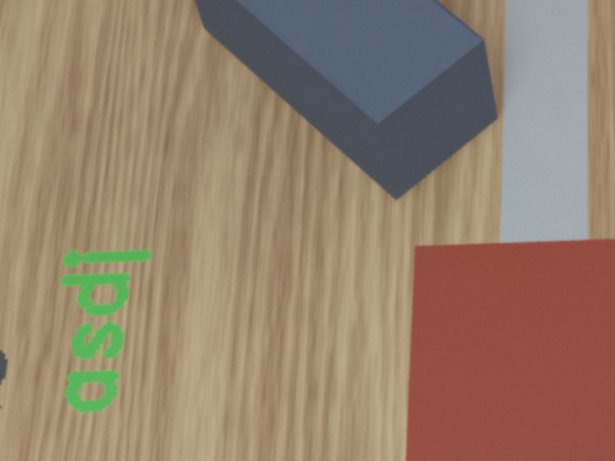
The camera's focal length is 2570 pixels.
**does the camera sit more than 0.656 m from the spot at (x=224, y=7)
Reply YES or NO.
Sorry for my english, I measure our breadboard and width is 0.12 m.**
NO

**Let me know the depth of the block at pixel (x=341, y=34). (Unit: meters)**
0.547 m

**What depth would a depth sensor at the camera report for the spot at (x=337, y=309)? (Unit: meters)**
0.548 m

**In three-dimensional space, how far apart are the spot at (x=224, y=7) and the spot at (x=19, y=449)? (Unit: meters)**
0.108 m

